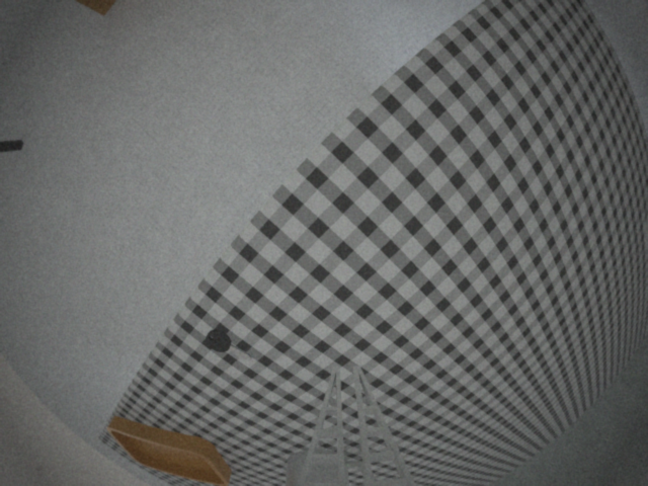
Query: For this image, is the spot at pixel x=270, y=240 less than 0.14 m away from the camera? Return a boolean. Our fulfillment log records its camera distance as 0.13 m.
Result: true
